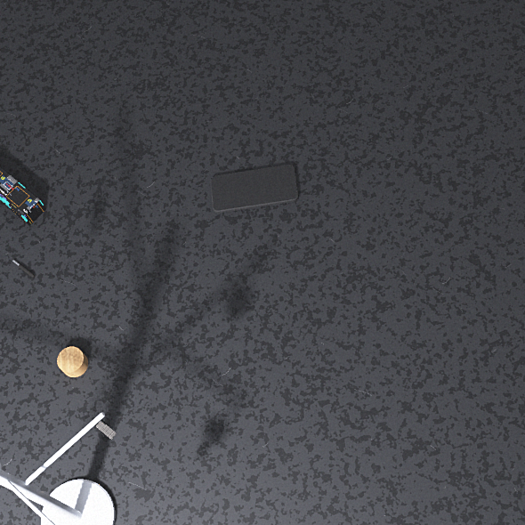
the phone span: 0.15 m.
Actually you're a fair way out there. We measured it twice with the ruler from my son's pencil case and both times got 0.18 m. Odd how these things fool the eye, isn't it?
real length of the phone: 0.18 m.
